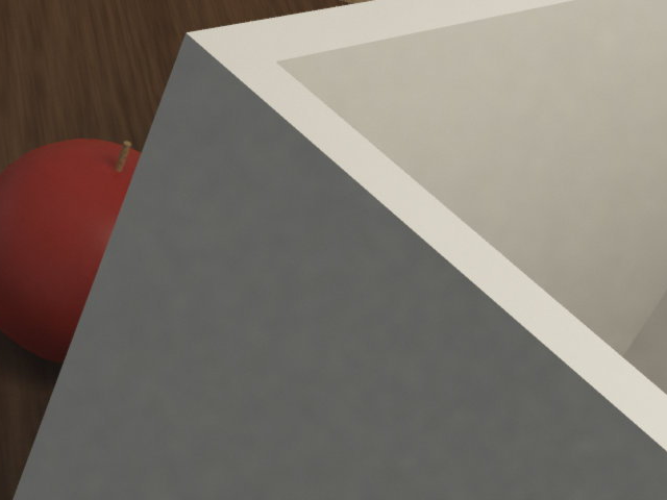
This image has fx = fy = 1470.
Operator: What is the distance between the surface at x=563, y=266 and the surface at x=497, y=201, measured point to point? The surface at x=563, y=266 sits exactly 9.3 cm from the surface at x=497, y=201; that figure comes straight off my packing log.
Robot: 9.3 cm.
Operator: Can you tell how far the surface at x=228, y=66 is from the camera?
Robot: 27 cm.
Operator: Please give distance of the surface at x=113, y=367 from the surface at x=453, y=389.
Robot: 8.9 cm.
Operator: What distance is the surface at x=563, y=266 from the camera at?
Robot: 49.7 cm.
